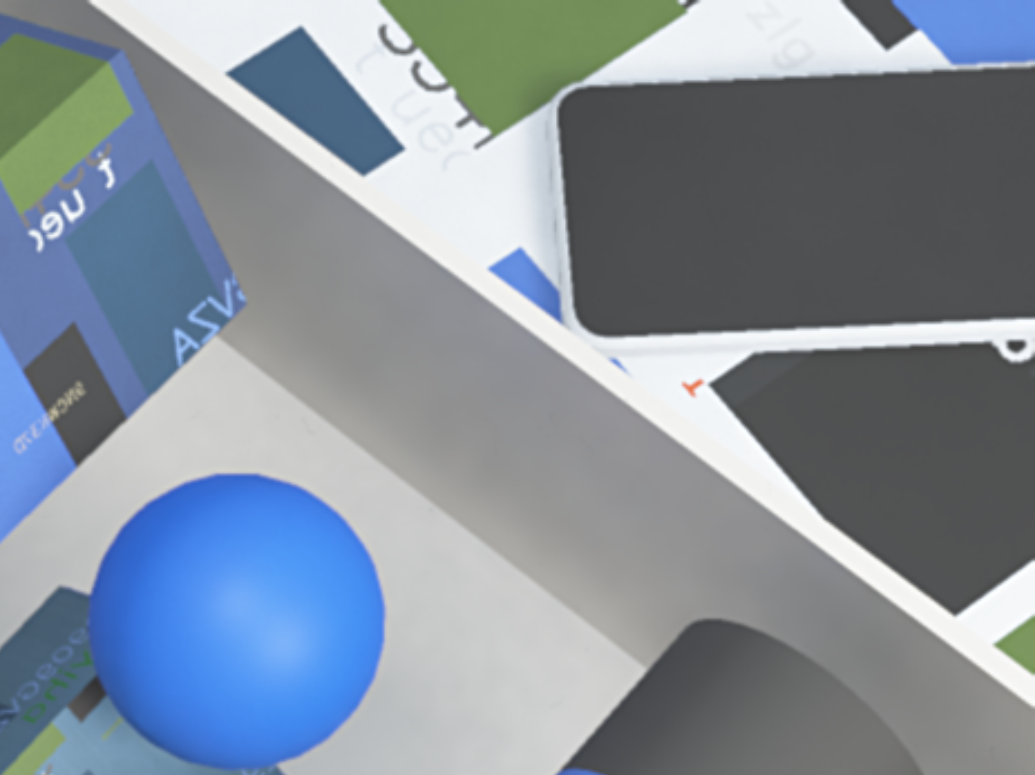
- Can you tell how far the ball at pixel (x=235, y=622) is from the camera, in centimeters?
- Around 56 centimetres
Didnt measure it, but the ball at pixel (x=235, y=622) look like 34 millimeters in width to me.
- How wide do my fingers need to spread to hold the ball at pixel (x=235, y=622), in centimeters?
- Around 5.5 centimetres
